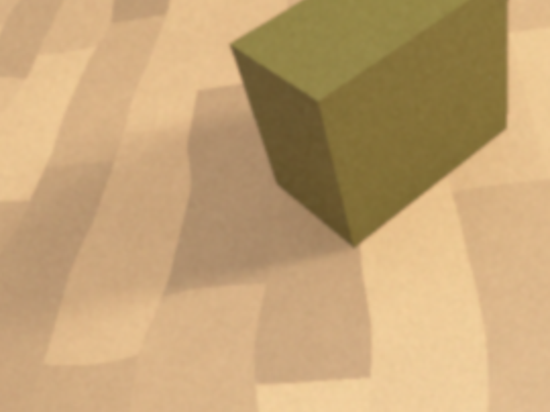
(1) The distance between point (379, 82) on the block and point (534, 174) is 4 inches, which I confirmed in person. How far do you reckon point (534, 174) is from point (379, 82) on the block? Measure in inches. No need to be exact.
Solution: 4 inches, going by the figure you gave.
